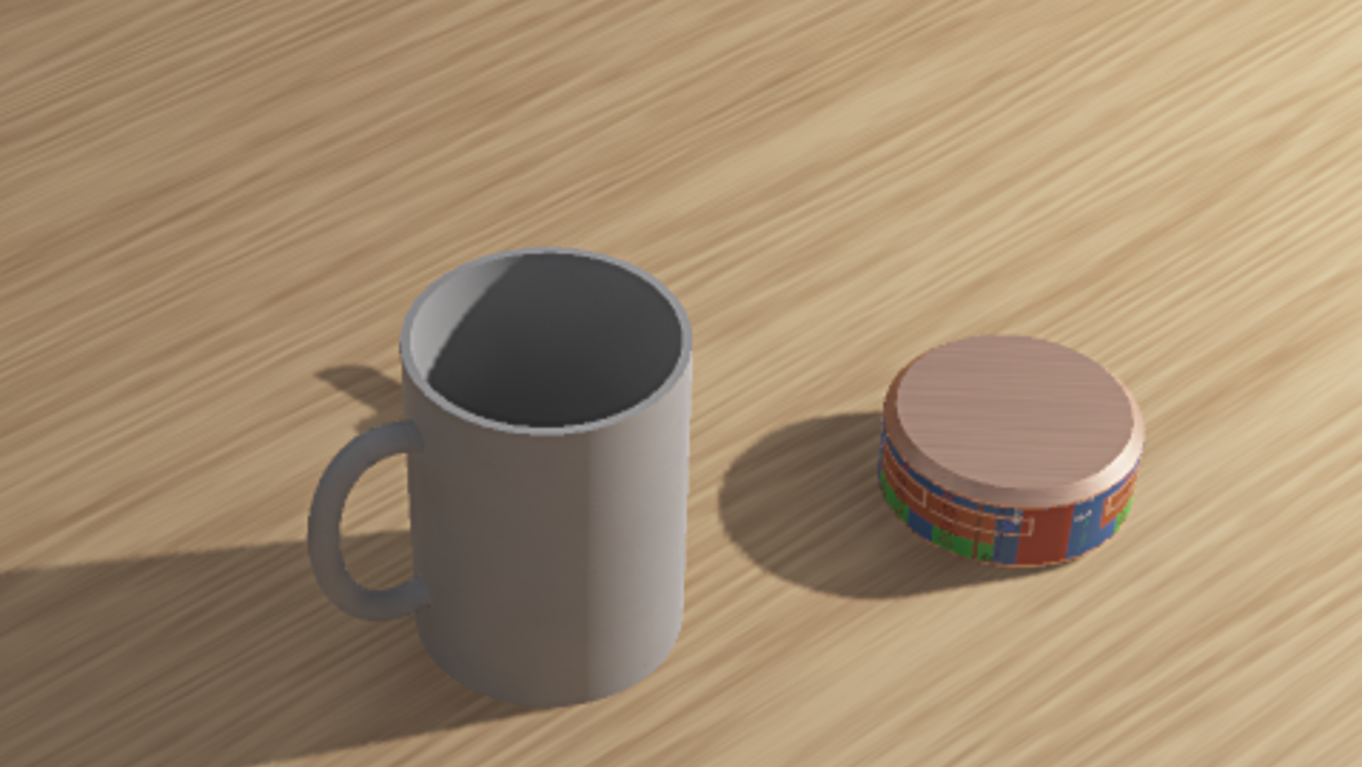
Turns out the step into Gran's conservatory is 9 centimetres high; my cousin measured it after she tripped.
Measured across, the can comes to 8.3 centimetres.
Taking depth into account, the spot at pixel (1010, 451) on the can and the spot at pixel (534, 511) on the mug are 17.9 centimetres apart.
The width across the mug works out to 10.8 centimetres.
